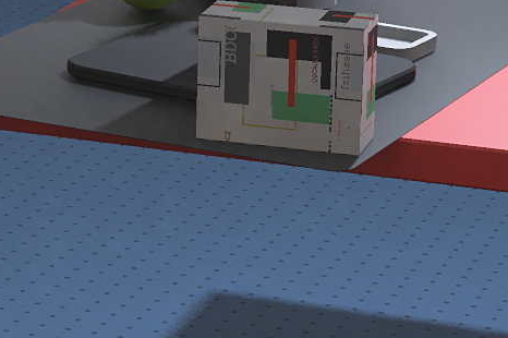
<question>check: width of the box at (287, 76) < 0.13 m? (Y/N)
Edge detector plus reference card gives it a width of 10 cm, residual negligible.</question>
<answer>Y</answer>
